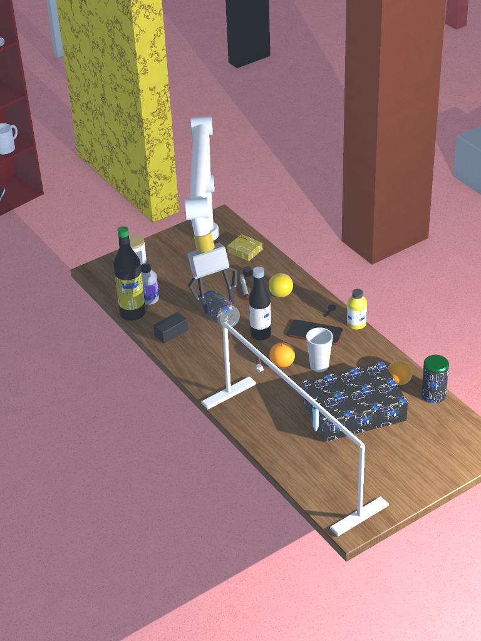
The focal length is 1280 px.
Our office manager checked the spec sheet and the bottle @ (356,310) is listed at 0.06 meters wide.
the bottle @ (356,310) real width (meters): 0.06
